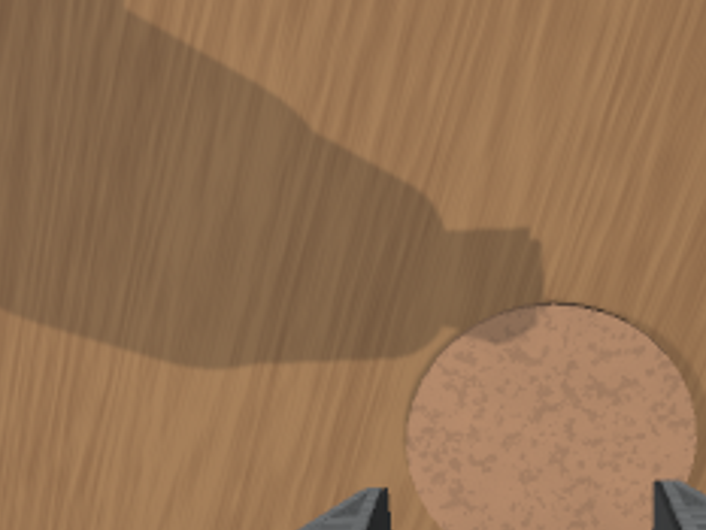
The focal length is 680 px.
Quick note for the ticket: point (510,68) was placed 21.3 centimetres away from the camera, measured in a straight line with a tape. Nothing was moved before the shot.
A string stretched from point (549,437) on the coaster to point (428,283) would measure 6.9 centimetres.
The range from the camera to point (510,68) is 21.3 centimetres.
